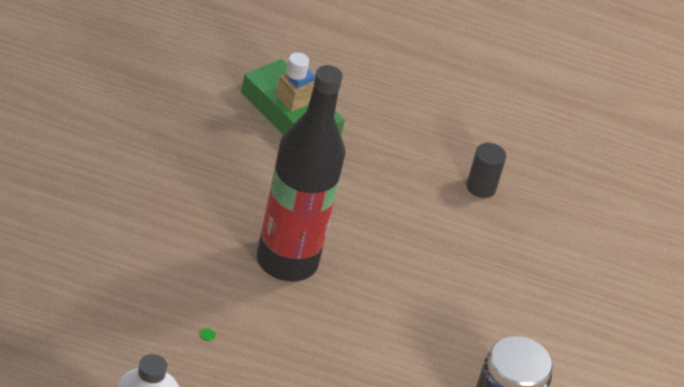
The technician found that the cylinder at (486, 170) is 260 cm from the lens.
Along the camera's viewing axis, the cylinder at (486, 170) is 260 cm out.
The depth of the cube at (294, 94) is 262 cm.
